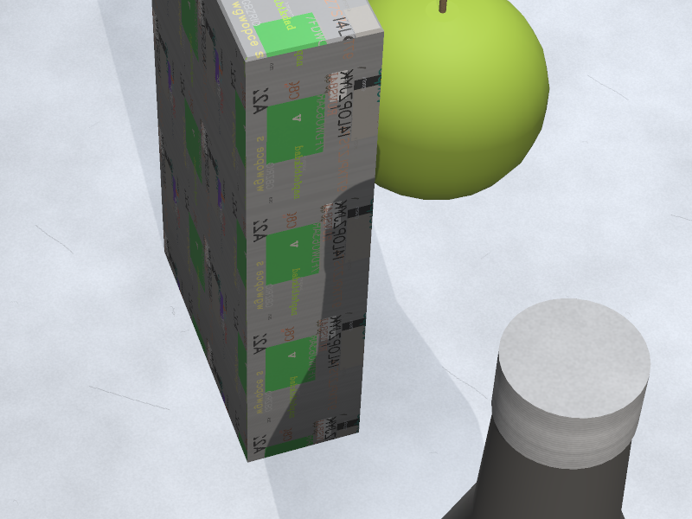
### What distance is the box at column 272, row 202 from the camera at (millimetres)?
Around 584 millimetres

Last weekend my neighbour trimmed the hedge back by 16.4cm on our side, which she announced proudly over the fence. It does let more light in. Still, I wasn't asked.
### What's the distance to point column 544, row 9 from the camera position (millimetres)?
Around 821 millimetres

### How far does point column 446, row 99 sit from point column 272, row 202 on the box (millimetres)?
Around 132 millimetres

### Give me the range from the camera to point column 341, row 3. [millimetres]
Around 554 millimetres

